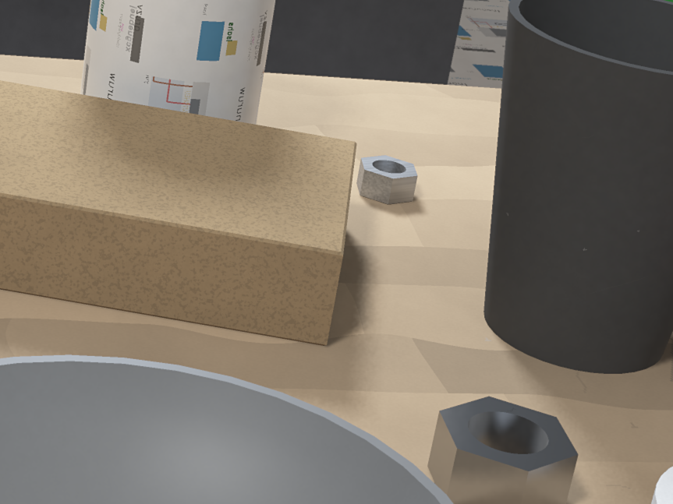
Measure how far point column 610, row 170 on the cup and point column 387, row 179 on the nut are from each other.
Around 5.5 inches, point to point.
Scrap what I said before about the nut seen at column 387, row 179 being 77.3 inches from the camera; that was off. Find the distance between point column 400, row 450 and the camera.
That's 18.6 inches.
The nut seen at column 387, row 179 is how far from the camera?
24.6 inches from the camera.
